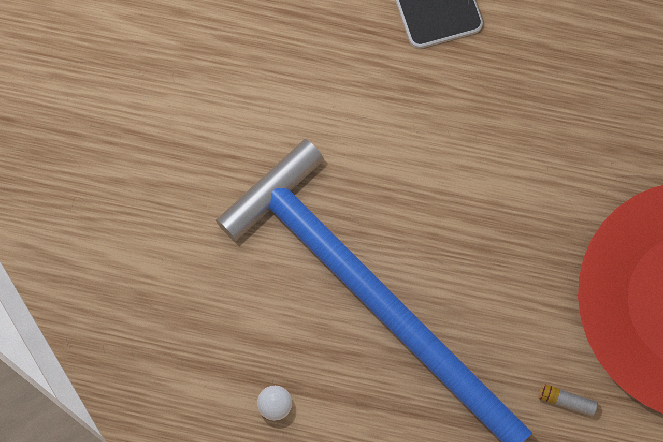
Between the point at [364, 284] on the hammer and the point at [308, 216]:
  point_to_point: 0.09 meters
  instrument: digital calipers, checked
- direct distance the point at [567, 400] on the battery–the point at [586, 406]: 0.02 meters.
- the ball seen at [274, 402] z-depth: 1.37 meters.
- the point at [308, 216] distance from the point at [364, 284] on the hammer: 0.09 meters.
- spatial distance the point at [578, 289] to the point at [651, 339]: 0.09 meters.
